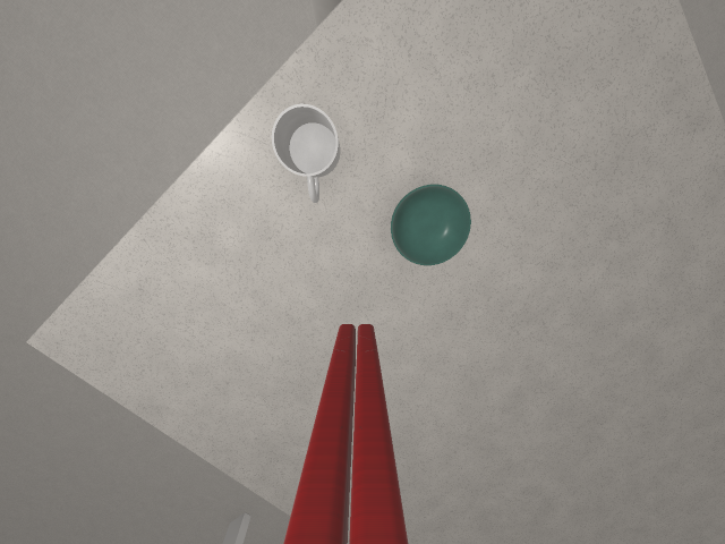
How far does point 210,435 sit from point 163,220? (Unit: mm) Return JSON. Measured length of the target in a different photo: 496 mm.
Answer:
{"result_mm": 464}
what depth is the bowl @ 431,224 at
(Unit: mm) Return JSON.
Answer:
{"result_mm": 480}
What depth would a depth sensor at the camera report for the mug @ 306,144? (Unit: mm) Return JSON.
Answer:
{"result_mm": 432}
